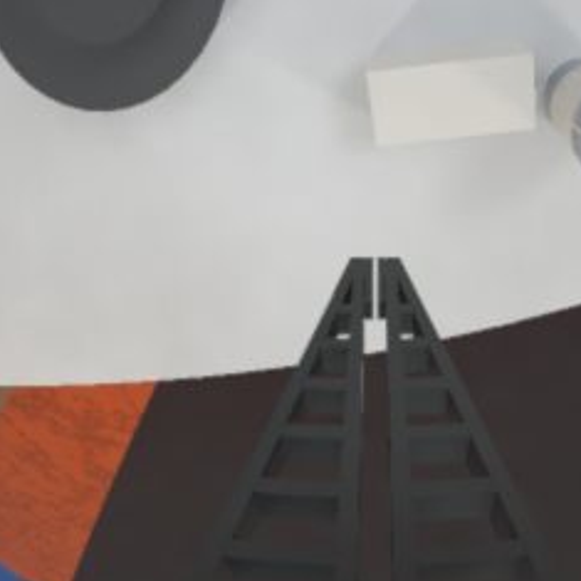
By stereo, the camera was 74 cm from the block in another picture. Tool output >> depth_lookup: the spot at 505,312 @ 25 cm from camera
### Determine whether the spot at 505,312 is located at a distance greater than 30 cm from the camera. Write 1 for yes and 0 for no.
0

